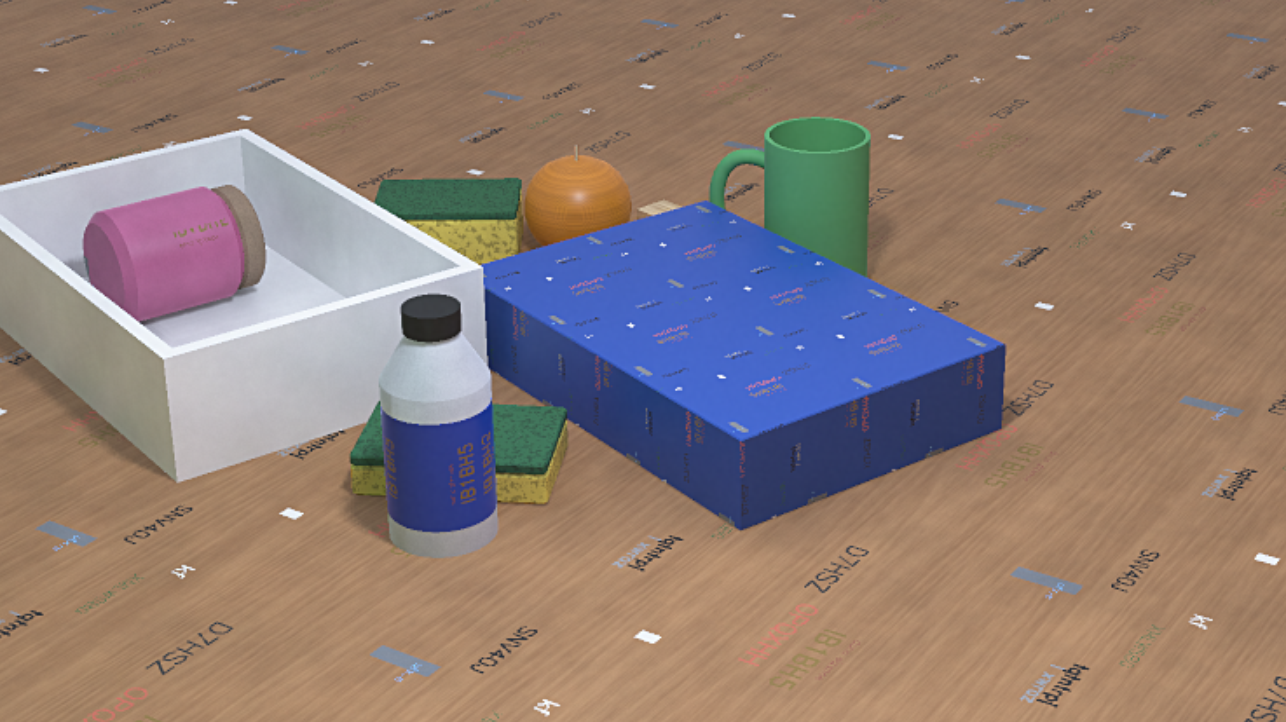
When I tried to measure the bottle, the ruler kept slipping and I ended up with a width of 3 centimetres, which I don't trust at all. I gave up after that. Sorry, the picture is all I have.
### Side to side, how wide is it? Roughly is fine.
6 centimetres

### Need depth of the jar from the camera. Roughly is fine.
140 centimetres

